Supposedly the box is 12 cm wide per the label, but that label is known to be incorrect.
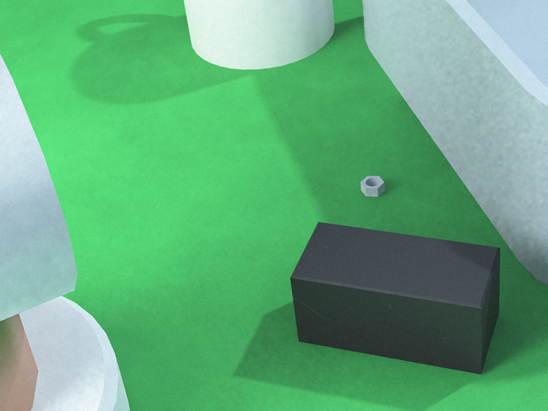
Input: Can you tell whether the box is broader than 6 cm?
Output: no
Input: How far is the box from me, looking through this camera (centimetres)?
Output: 41.9 cm
